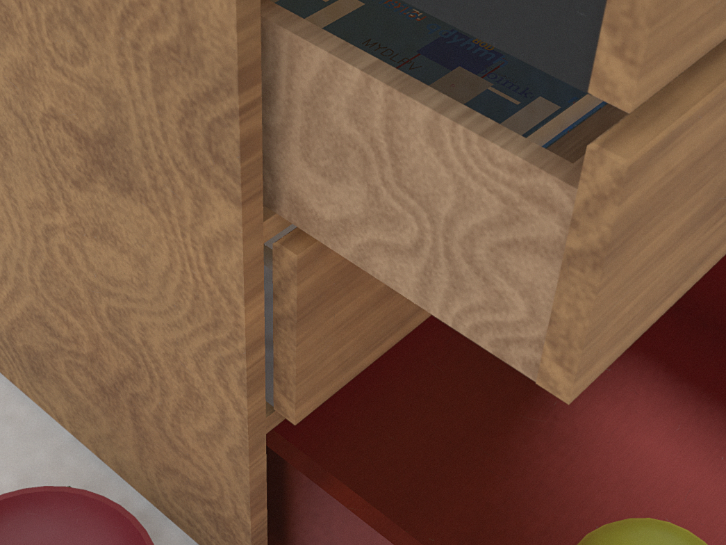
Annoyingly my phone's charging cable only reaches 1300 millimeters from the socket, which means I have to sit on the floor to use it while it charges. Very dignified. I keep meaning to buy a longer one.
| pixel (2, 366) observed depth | 653 millimeters |
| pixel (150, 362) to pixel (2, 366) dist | 165 millimeters |
